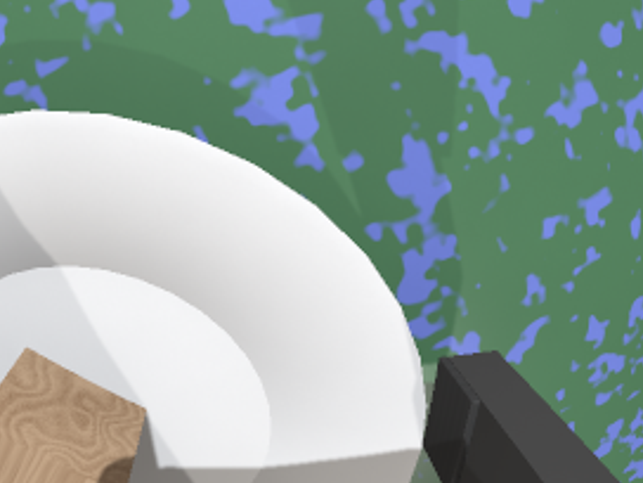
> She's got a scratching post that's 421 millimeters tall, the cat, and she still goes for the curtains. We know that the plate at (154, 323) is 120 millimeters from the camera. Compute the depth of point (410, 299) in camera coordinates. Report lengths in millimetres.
134
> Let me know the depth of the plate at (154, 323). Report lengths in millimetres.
120
